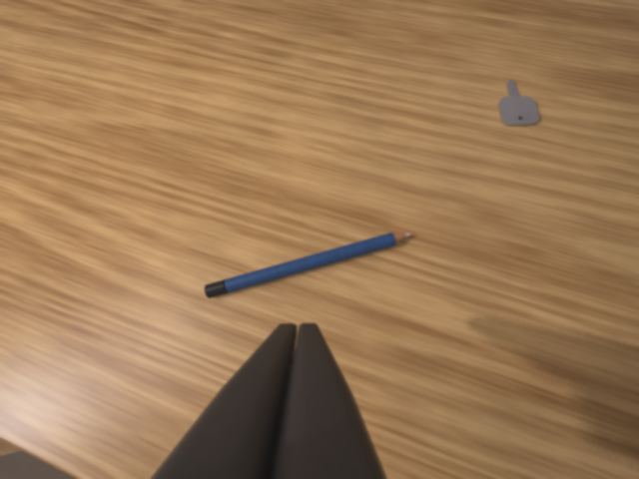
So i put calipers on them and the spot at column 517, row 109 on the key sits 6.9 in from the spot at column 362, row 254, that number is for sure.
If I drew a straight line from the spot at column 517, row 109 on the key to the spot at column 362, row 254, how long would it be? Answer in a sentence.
Going straight from the spot at column 517, row 109 on the key to the spot at column 362, row 254 covers 6.9 in.
